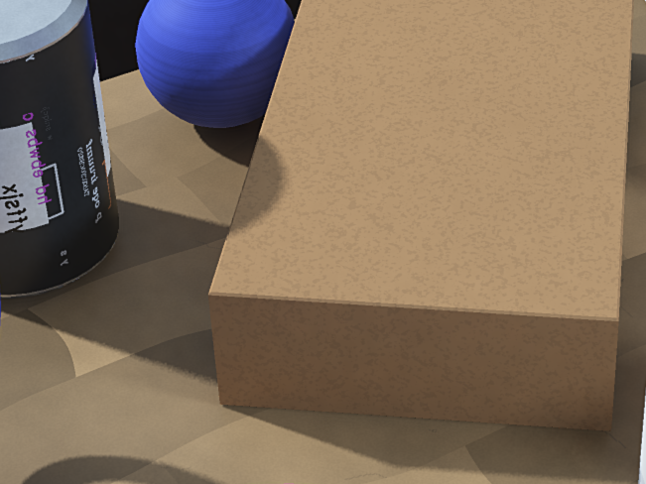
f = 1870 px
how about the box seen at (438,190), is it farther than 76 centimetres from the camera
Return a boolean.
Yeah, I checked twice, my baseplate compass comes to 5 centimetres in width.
false
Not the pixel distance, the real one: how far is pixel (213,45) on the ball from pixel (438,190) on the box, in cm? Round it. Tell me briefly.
roughly 13 centimetres
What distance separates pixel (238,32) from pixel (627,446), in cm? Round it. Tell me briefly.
Approximately 23 centimetres.
